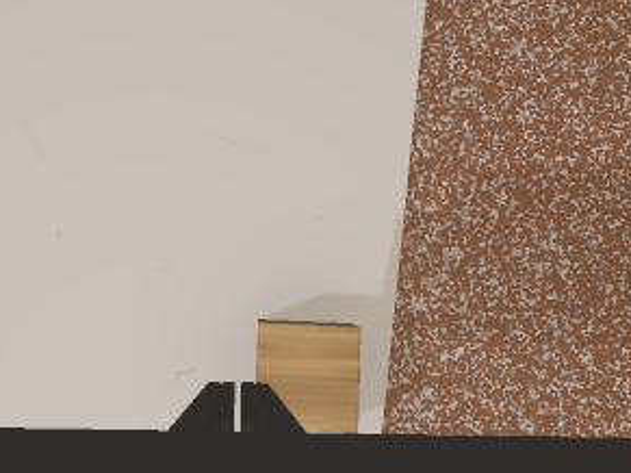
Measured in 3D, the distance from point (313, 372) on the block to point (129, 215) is 7 cm.
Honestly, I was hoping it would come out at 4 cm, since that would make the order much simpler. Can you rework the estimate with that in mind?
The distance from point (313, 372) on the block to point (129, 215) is 7 cm.
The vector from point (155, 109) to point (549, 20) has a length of 12 cm.
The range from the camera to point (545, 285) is 26 cm.
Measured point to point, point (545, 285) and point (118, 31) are 15 cm apart.
